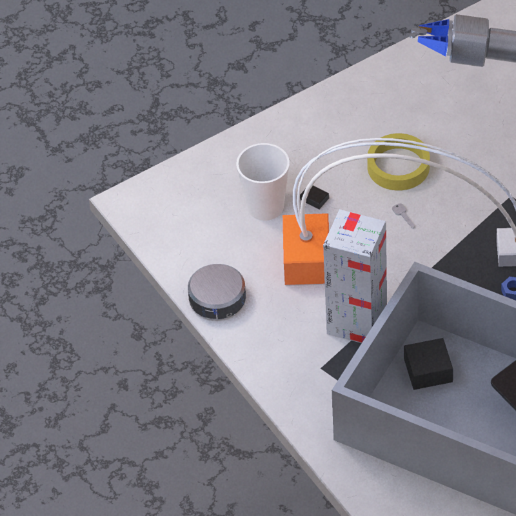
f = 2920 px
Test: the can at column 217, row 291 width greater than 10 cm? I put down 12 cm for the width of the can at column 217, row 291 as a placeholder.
No

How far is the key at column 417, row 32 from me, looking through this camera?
419 cm

